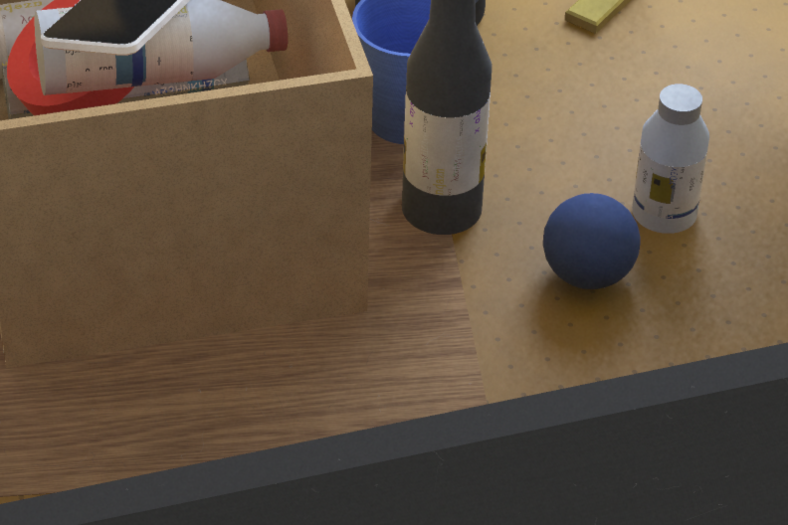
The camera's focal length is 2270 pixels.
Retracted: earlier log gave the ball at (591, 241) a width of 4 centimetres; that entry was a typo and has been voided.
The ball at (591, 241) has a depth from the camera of 158 centimetres.
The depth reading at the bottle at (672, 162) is 162 centimetres.
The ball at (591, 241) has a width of 7 centimetres.
